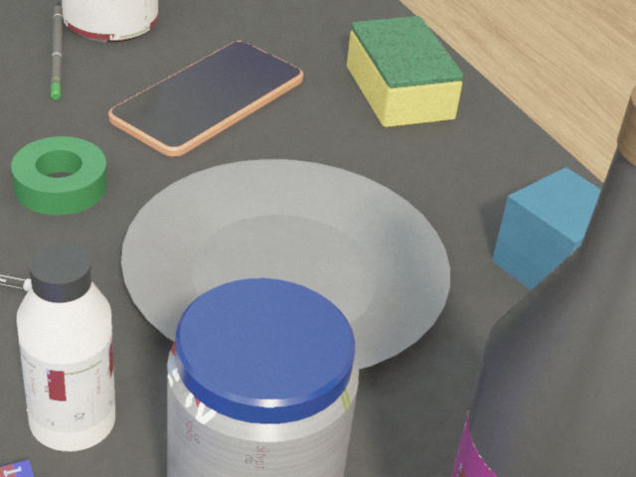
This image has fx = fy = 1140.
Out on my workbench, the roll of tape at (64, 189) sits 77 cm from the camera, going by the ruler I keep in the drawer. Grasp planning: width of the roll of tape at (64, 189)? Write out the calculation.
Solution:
Depth = 77.0 cm (given)
Edge pixels: (12, 177), (106, 173)
Span in the image = √((106 − 12)² + (177 − 173)²) = 94 px
Physical span = depth × span in the image / focal length = 77.0 × 94 / 1140 = 6.3 cm
